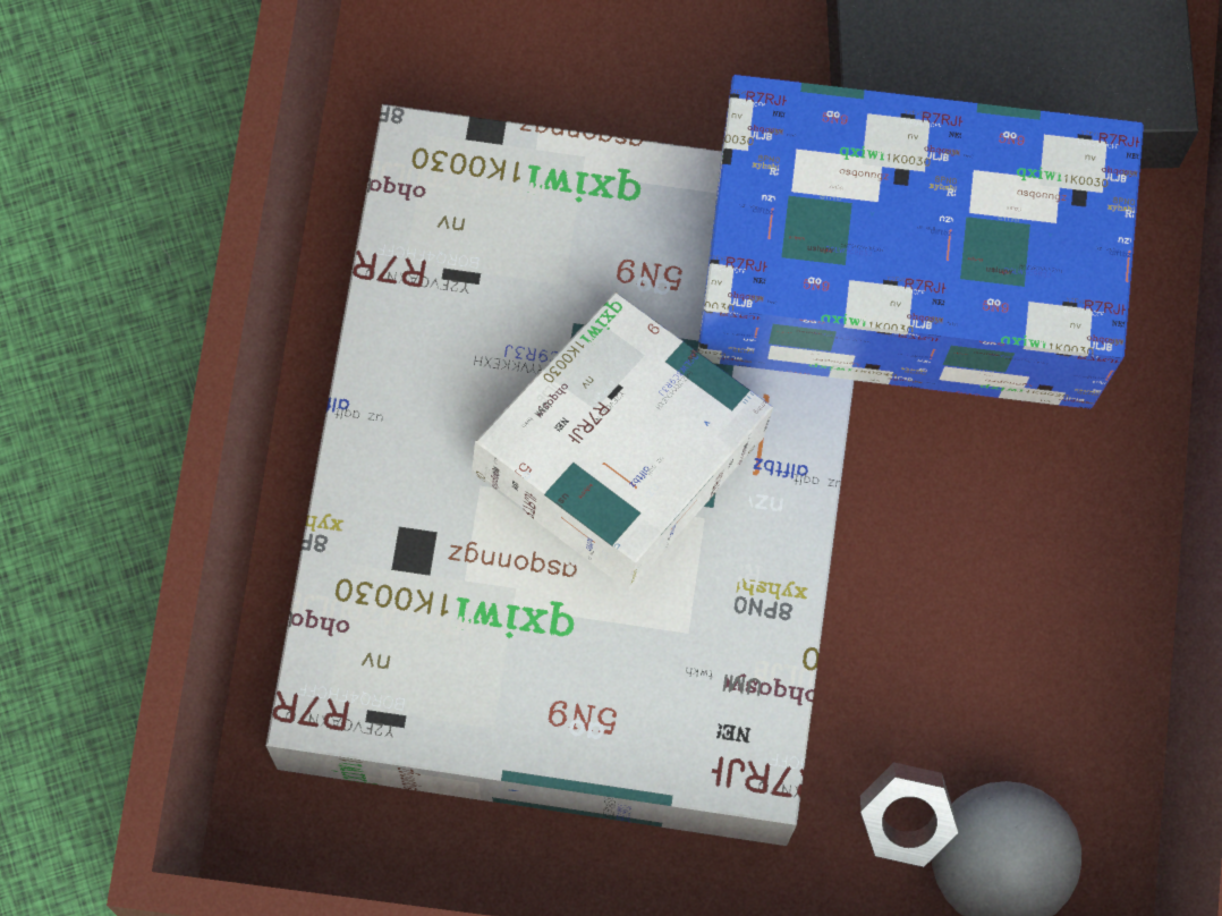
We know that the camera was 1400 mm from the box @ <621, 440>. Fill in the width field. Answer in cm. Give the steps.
Distance from the camera ≈ 140.0 cm (from the question)
Edge pixels: (543, 369), (700, 508)
Apparent size = √((700 - 543)² + (508 - 369)²) = 210 px
Focal length ≈ 2880 px
Physical size = distance from the camera · apparent size / focal length = 140.0 · 210 / 2880 = 10.2 cm
